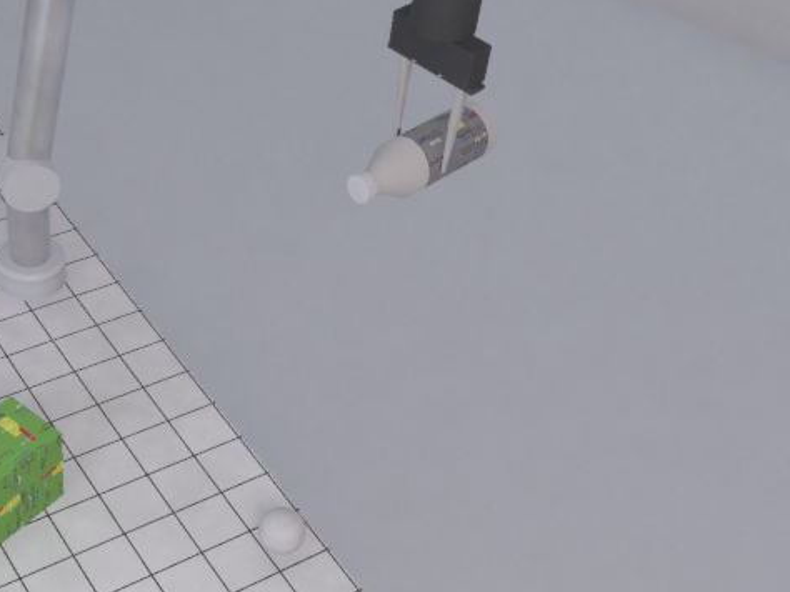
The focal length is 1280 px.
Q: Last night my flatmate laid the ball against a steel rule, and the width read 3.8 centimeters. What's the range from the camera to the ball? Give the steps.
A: Actual size ≈ 3.8 cm (given)
Edges: (259, 531), (305, 531)
Size in pixels = 305 − 259 = 46 px
Depth = focal length × actual size / size in pixels = 1280 × 3.8 / 46 = 105.7 cm
